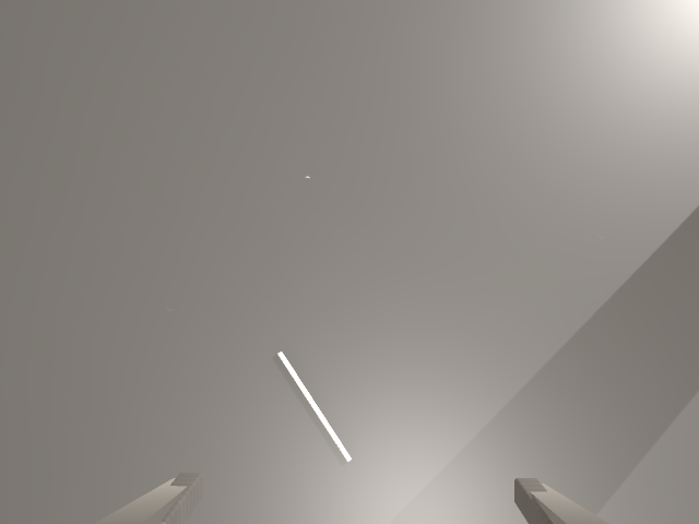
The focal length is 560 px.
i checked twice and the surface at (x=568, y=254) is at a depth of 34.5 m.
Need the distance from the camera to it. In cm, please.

Roughly 34.5 cm. The 34.5 m figure must have the wrong number or unit.

